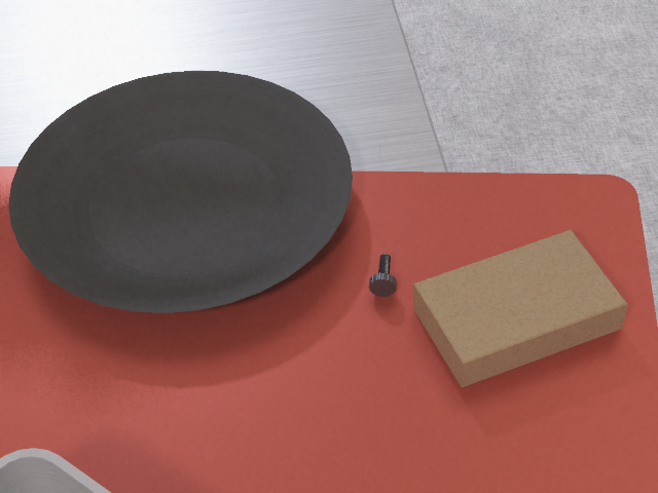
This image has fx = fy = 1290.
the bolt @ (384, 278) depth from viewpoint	667 mm
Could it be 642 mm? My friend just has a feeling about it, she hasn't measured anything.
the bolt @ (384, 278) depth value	667 mm
